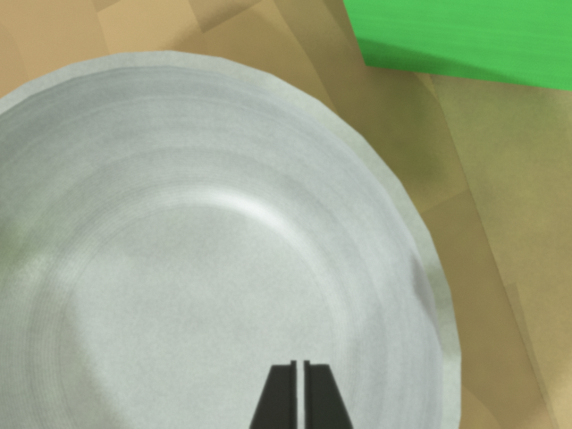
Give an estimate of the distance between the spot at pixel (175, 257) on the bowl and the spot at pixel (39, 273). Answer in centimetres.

3.4cm.

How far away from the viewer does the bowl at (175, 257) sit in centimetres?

16.5cm.

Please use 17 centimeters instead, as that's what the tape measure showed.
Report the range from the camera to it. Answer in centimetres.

17cm.

